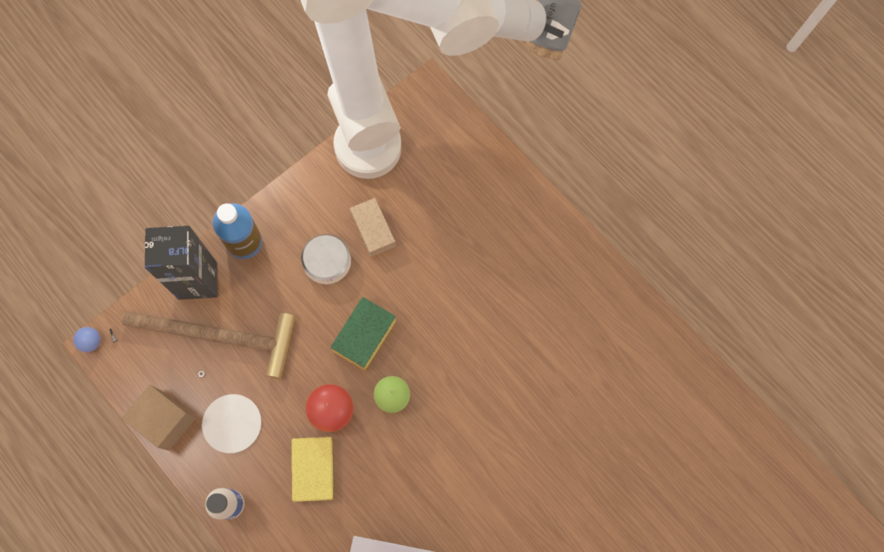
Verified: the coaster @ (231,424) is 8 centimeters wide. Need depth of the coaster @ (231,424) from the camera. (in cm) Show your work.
Real size ≈ 8.0 cm, as given
Edge pixels: (202, 423), (260, 423)
Size in pixels = 260 - 202 = 58 px
Focal length ≈ 870 px
Distance from the camera = focal length × real size / size in pixels = 870 × 8.0 / 58 = 120.0 cm
